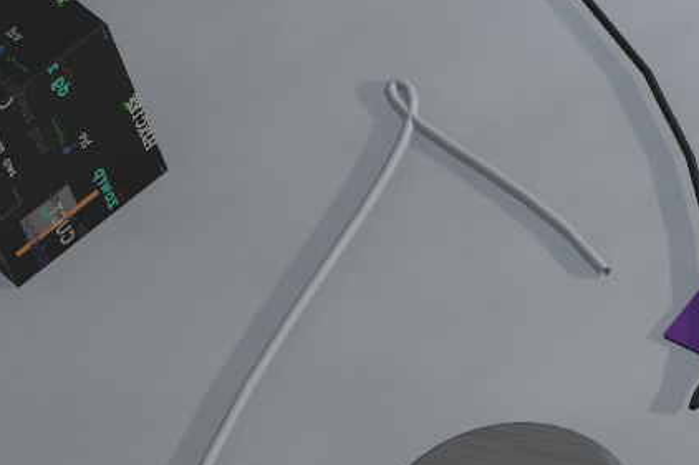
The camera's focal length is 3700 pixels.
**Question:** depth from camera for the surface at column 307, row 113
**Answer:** roughly 128 cm

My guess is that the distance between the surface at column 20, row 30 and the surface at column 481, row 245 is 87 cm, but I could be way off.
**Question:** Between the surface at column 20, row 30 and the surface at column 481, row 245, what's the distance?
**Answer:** roughly 17 cm

